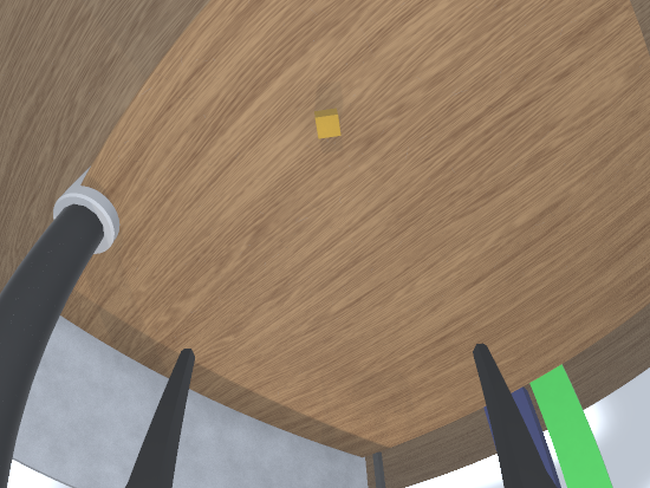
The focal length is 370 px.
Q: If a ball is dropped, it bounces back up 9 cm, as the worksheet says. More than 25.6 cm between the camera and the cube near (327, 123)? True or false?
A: true
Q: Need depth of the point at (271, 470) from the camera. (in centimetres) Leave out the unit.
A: 64.6
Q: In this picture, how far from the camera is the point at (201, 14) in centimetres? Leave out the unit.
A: 27.4
